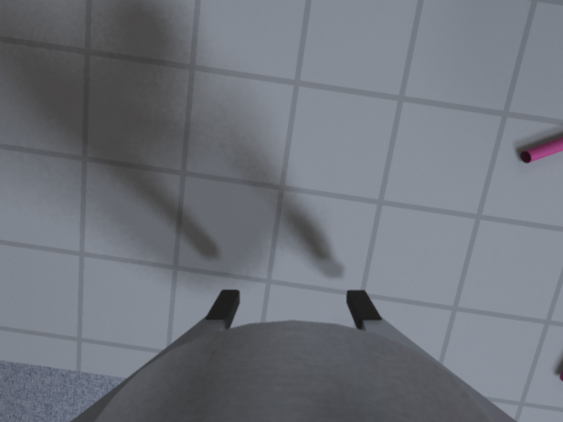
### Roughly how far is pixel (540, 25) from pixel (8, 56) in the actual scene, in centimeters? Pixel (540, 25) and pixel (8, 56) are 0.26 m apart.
26

